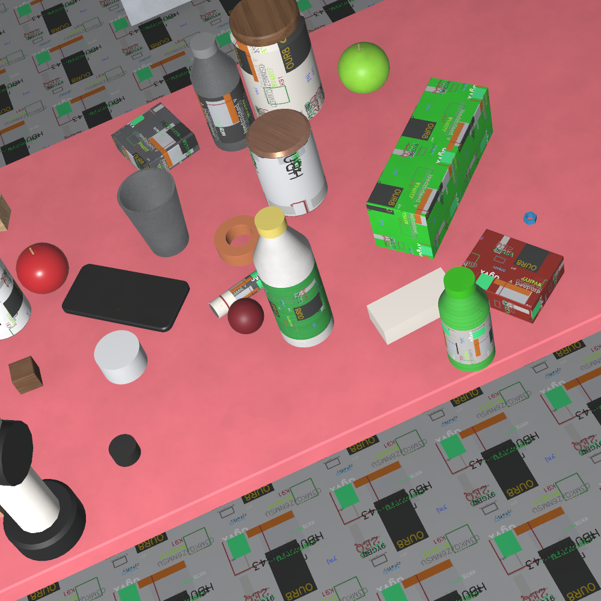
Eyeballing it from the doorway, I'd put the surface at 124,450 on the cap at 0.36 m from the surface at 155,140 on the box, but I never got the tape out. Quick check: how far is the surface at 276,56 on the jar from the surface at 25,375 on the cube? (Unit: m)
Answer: 0.46 m.
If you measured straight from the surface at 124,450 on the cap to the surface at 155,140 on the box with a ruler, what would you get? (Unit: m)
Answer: 0.43 m.
